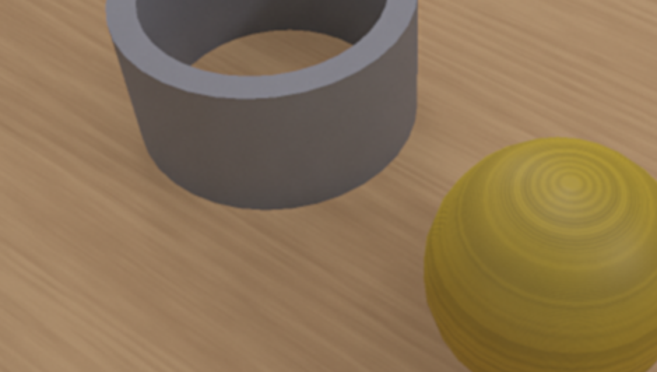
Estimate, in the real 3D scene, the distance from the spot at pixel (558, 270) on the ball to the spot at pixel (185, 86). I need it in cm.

approx. 12 centimeters

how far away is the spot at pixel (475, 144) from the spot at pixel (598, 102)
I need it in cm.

approx. 5 centimeters

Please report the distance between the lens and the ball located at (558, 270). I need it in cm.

approx. 21 centimeters

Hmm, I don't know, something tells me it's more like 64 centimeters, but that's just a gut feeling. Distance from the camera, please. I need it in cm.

approx. 21 centimeters

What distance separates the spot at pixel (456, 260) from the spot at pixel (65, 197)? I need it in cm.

approx. 14 centimeters

